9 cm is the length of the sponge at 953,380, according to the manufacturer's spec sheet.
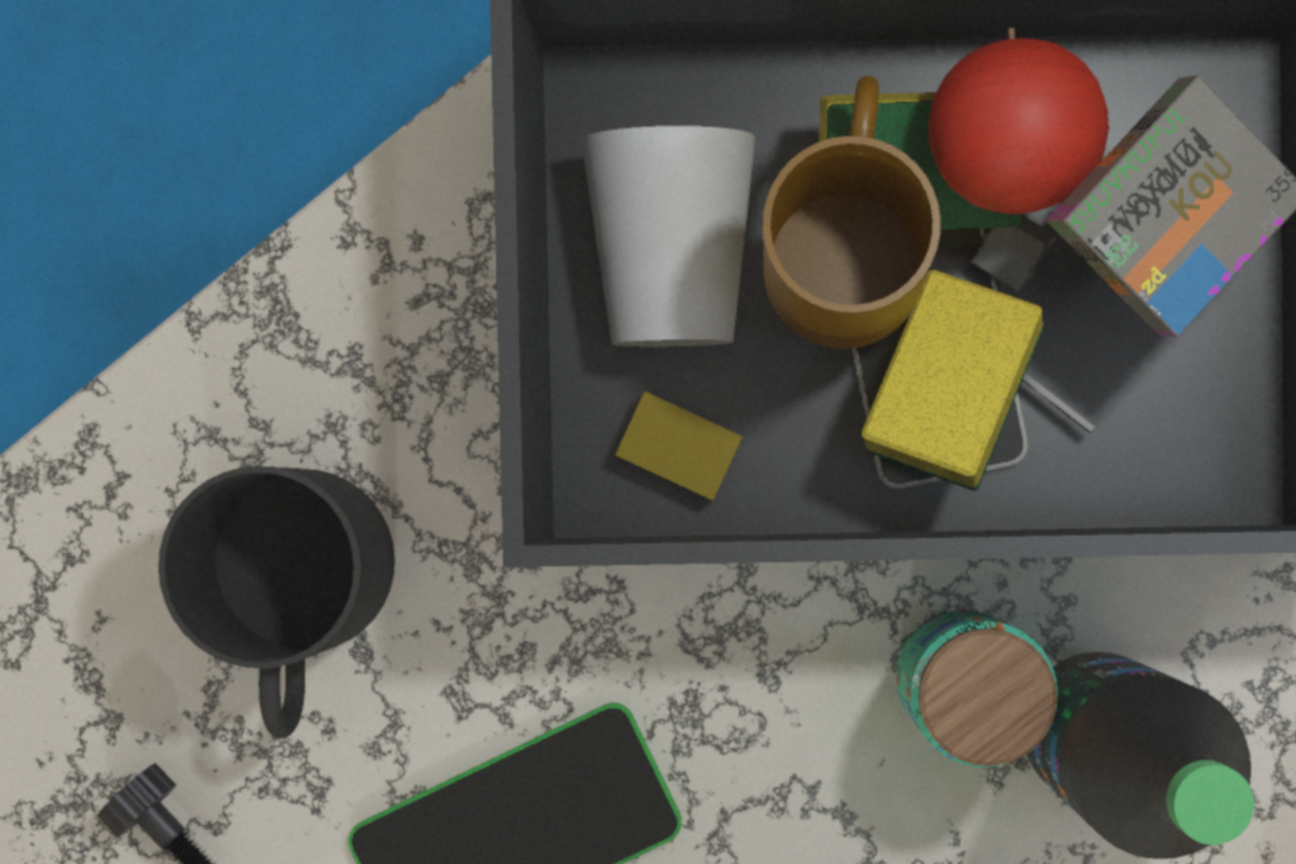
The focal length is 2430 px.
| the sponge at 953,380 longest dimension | 9 cm |
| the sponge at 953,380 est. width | 6 cm |
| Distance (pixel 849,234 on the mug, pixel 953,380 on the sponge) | 8 cm |
